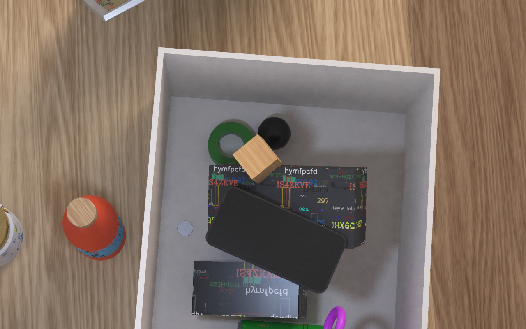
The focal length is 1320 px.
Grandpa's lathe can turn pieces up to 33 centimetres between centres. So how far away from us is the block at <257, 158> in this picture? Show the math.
True span ≈ 3.7 cm
Edges: (244, 169), (271, 148)
Span in the image = √((271 − 244)² + (169 − 148)²) = 34 px
Depth = focal length × true span / span in the image = 1320 × 3.7 / 34 = 143.6 cm
